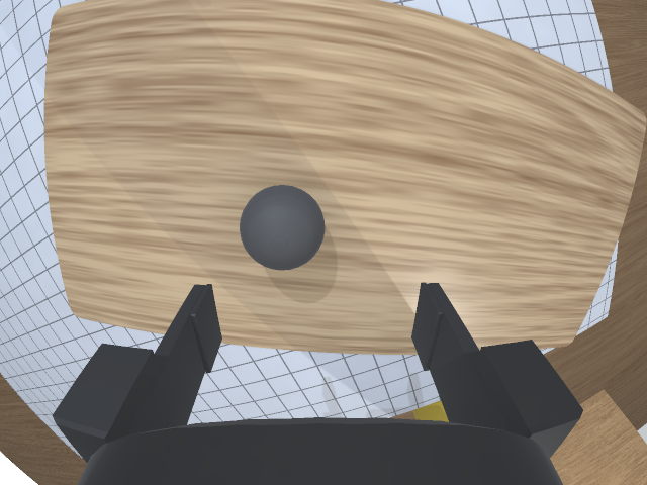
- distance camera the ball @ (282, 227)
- About 0.191 meters.
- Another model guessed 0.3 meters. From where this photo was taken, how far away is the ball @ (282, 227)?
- Looks like 0.191 meters.
